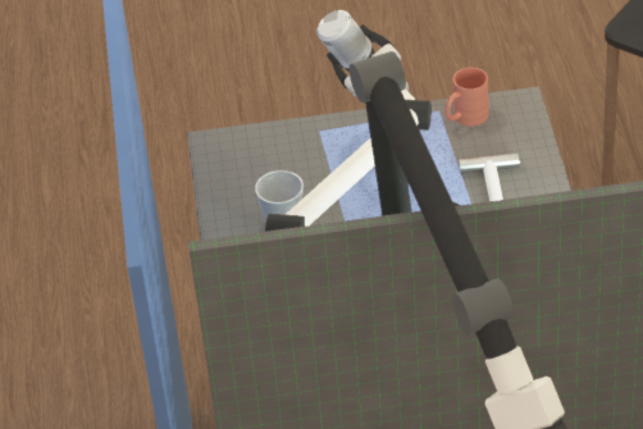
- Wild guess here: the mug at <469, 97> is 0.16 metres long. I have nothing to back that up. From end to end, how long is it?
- 0.11 metres end to end.
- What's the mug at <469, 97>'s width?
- I'd put it at 0.07 metres.
